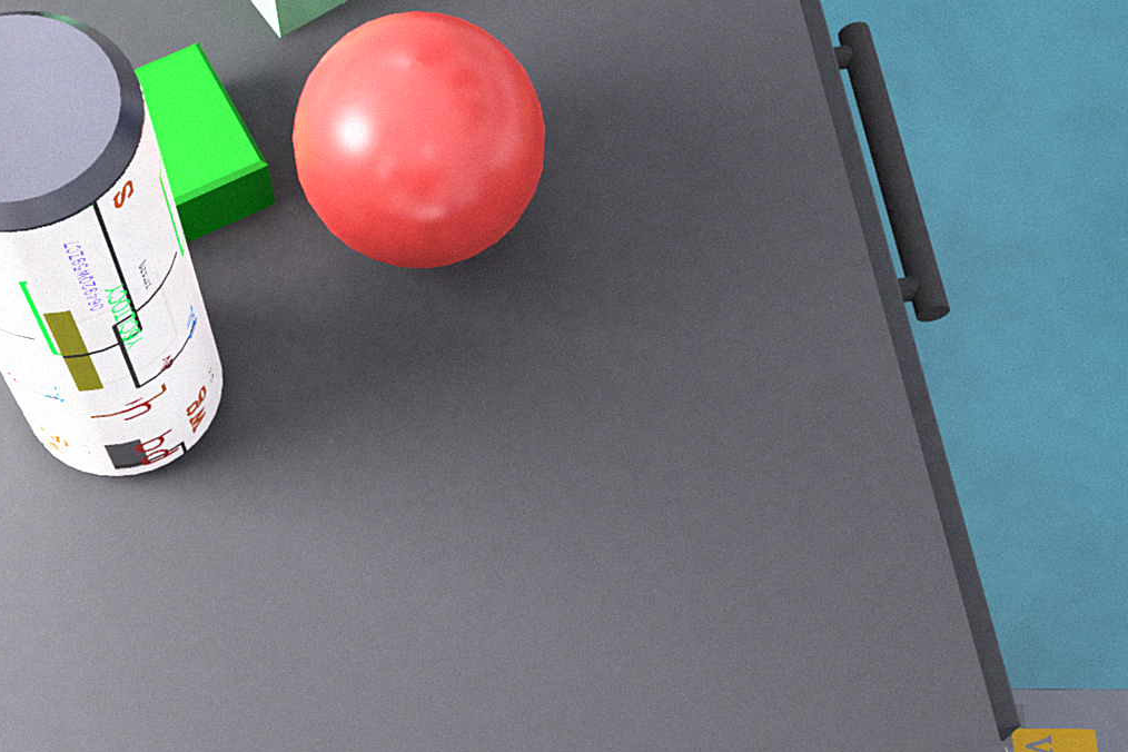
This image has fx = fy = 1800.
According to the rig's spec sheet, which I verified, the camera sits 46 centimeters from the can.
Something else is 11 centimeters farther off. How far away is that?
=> 57 centimeters
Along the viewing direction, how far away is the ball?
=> 56.4 centimeters
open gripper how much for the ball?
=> 8.1 centimeters
